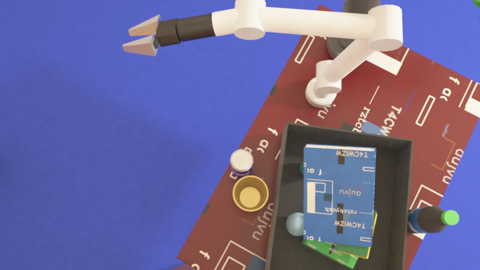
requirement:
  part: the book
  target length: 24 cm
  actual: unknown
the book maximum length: 22.4 cm
